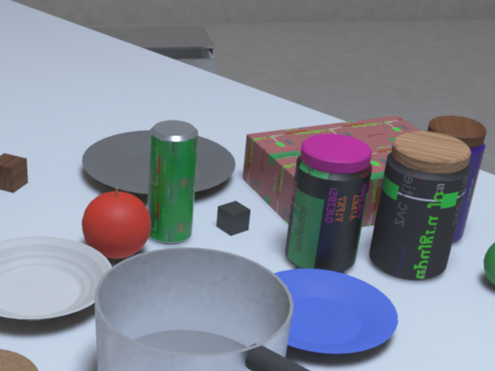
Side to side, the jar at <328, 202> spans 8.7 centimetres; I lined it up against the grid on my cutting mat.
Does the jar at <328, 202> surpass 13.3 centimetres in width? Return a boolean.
False
